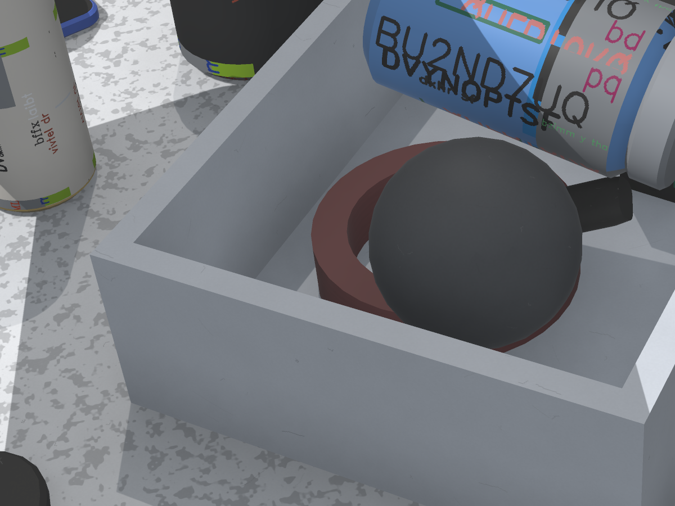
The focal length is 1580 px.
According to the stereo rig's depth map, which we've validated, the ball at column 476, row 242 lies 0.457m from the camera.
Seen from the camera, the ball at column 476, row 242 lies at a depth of 0.457m.
